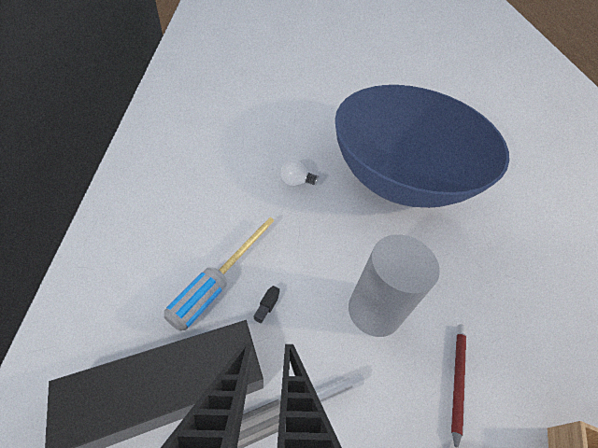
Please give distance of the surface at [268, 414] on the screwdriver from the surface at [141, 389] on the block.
82 mm

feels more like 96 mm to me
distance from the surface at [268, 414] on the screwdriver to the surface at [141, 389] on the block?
82 mm

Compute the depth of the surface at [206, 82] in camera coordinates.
488 mm

